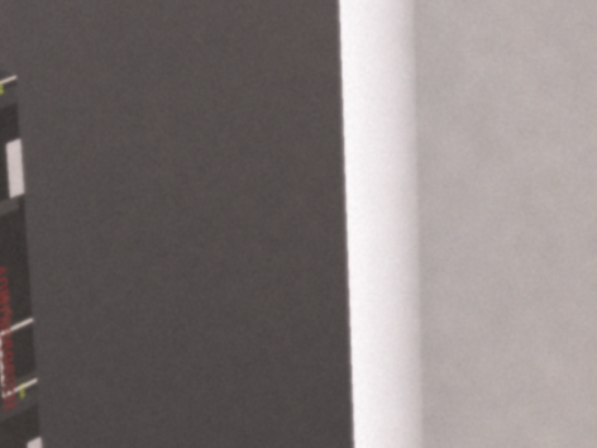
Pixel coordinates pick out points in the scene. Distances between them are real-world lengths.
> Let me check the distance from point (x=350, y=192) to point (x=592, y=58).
The distance from point (x=350, y=192) to point (x=592, y=58) is 5.1 centimeters.
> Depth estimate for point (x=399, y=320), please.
The scene depth at point (x=399, y=320) is 47.7 centimeters.
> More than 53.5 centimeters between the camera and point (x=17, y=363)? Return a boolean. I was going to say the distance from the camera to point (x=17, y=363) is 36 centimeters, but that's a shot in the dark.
True.
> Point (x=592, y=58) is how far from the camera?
Seen from the camera, point (x=592, y=58) lies at a depth of 45.7 centimeters.
